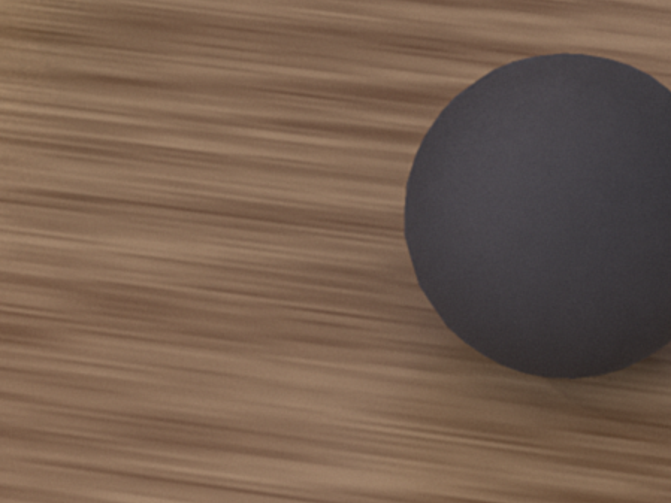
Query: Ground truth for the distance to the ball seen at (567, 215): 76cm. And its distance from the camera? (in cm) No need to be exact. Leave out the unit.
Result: 76
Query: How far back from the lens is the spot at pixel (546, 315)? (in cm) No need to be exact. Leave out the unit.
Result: 77
